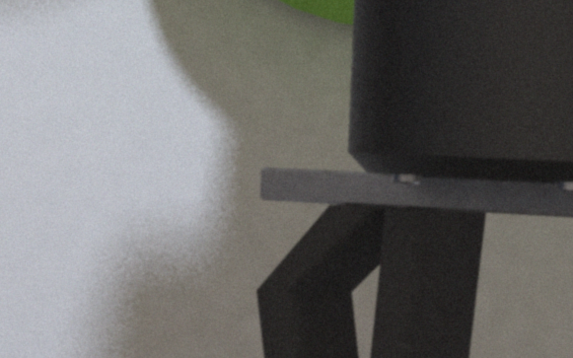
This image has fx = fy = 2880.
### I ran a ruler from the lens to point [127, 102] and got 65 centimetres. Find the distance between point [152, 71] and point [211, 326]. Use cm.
6.5 centimetres

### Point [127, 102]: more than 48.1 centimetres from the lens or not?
yes

